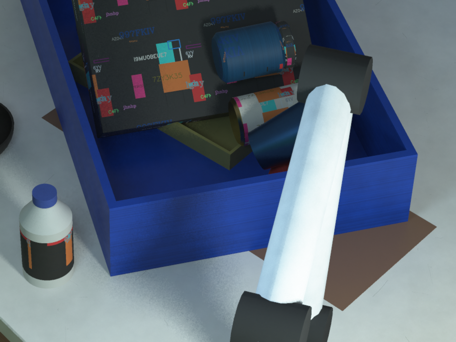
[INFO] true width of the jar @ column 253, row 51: 0.07 m
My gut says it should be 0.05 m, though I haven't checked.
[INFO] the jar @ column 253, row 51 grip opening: 0.07 m
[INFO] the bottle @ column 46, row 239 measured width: 0.06 m
